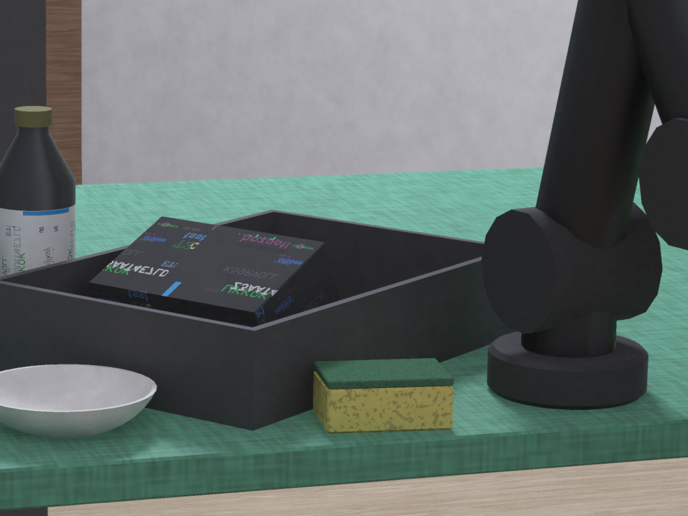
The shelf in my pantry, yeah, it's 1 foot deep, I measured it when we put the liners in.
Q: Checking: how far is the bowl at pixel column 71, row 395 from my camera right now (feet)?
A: approx. 6.2 feet
